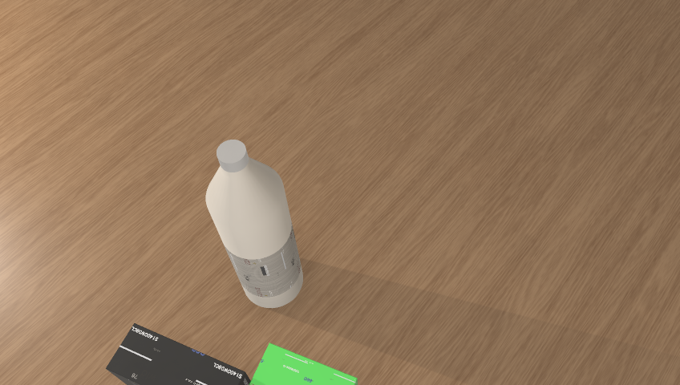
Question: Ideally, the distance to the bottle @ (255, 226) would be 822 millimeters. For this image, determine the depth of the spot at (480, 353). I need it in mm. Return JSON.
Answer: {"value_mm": 782}

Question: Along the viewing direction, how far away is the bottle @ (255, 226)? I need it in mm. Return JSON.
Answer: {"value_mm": 636}

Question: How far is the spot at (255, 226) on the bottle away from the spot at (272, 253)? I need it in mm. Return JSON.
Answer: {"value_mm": 72}

